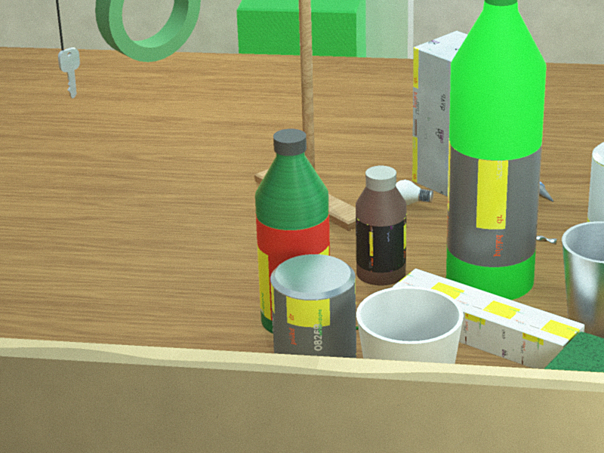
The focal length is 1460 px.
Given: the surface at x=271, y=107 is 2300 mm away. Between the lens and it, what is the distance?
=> 2300 mm
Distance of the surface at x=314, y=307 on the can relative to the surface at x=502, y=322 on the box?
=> 239 mm
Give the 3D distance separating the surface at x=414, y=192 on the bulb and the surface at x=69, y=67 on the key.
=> 540 mm
